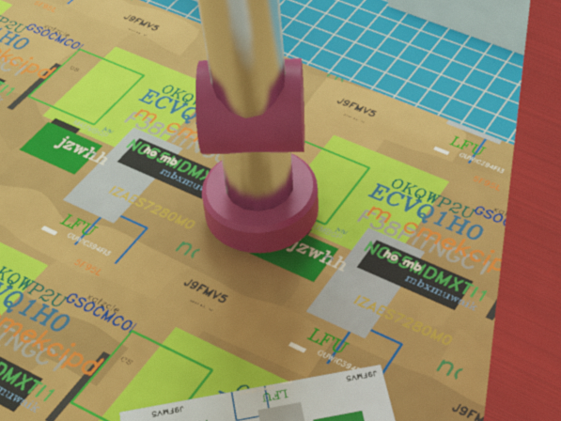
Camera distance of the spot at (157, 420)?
~103 cm
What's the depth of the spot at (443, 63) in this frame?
~266.5 cm
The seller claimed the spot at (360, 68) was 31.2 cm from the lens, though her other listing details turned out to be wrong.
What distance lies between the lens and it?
~266.8 cm
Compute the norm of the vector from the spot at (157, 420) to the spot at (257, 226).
~18.7 cm
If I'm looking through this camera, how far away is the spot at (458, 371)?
~104.2 cm
